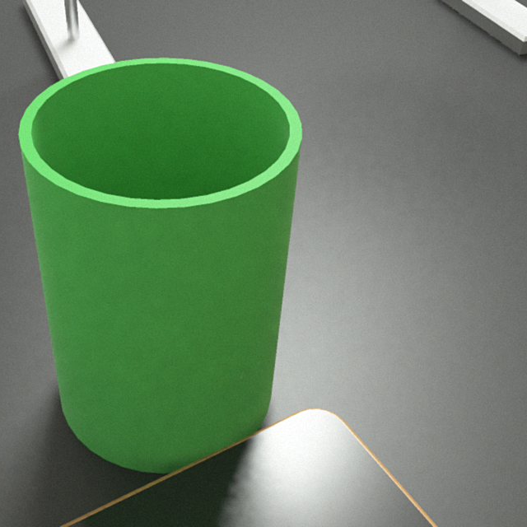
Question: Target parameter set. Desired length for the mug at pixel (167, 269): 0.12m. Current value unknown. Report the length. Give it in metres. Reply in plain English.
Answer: Maybe 0.118m.

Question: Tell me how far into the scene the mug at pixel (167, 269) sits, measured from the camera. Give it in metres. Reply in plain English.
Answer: 0.186m or so.

